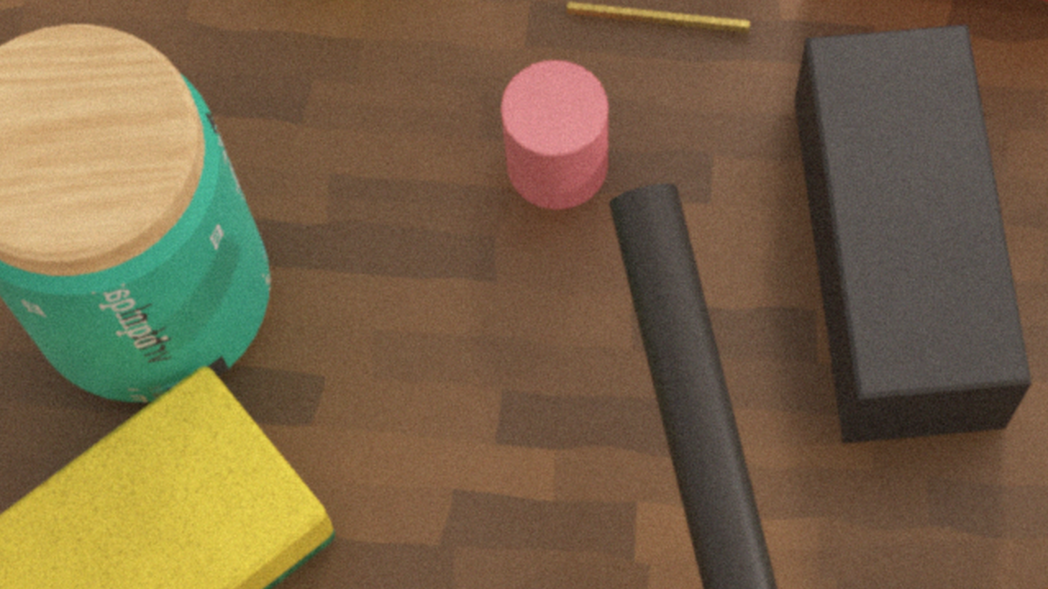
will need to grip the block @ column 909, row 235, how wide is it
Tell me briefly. About 6.5 cm.
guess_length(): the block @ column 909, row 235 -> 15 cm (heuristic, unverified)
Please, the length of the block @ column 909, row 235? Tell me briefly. Around 14.3 cm long.
